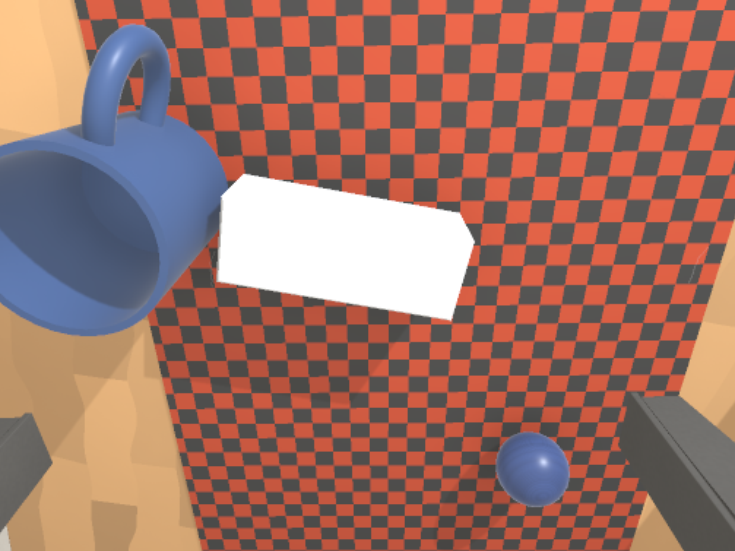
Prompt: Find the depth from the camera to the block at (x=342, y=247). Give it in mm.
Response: Maybe 202 millimeters.

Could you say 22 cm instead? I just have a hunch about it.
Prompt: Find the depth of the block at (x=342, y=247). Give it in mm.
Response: Somewhere near 202 millimeters.

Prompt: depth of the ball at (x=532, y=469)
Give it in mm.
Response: Roughly 262 millimeters.

